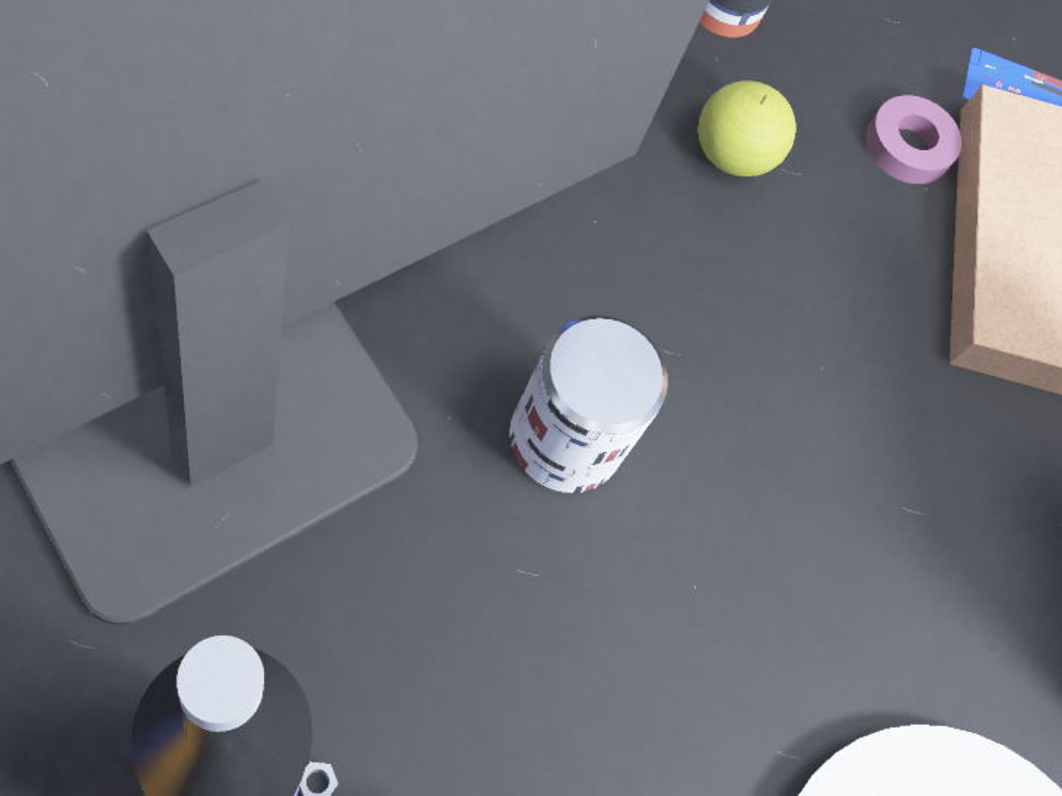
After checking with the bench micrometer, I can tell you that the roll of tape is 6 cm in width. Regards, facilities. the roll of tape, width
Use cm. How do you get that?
Real size = 6.0 cm, as given
So the width is 6.0 cm.
